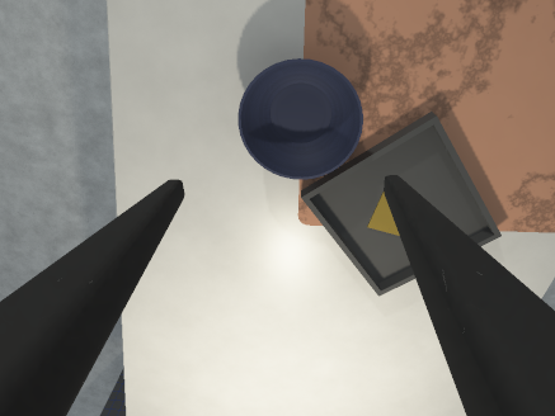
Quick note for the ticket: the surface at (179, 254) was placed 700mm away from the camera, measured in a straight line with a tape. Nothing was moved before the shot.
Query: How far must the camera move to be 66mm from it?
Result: 634mm
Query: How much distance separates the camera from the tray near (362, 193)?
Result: 603mm
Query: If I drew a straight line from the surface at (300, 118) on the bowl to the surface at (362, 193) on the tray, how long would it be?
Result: 168mm
